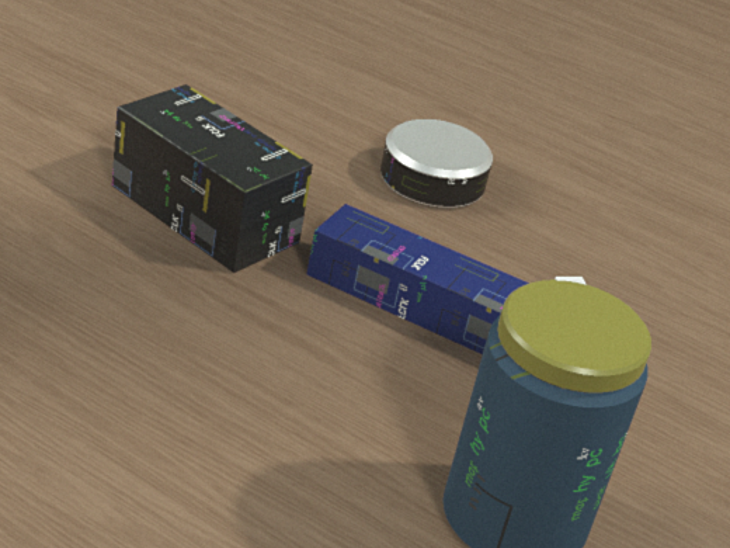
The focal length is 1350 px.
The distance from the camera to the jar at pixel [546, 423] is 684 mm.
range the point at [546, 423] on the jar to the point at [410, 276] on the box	237 mm.
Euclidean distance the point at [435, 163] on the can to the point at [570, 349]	374 mm.
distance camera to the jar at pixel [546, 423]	684 mm.
